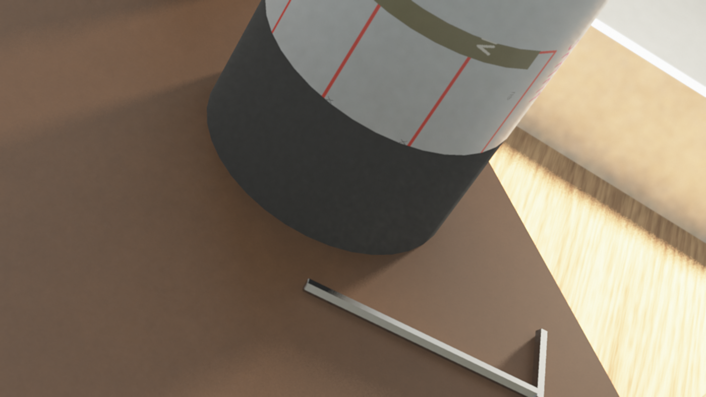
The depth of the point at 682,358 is 1490 mm.
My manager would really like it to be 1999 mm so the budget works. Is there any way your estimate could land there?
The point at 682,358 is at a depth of 1490 mm.
